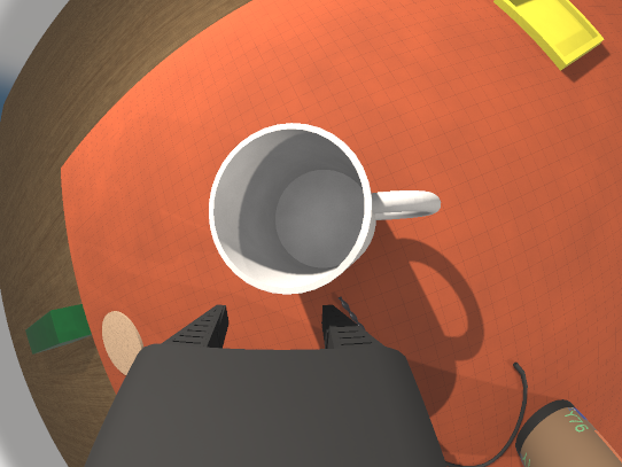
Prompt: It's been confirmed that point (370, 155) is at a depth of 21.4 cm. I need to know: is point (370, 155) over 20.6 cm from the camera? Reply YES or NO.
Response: YES

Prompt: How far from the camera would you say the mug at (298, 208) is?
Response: 22.4 cm

